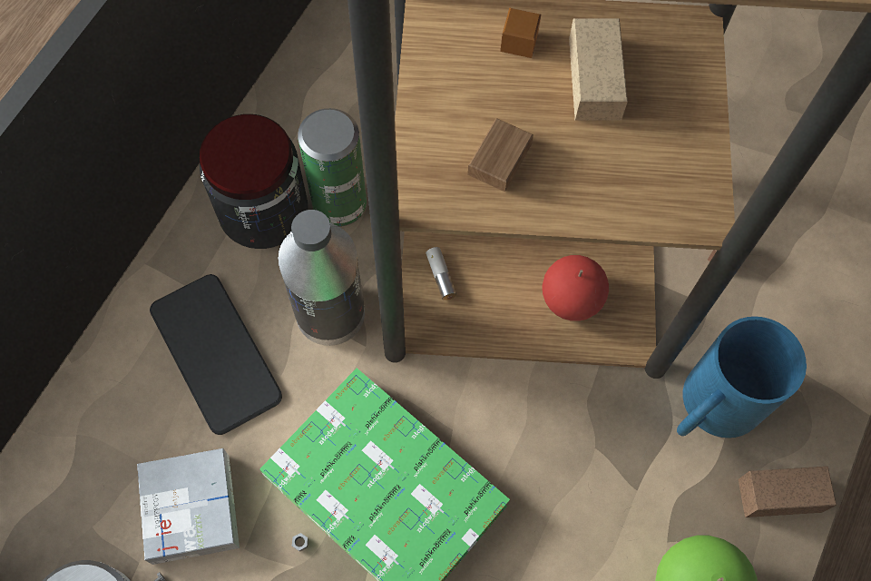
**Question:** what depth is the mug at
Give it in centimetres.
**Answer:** 93 cm

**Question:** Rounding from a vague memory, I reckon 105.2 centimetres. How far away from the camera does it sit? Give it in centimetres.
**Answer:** 93 cm

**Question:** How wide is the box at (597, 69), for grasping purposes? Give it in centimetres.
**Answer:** 3.7 cm

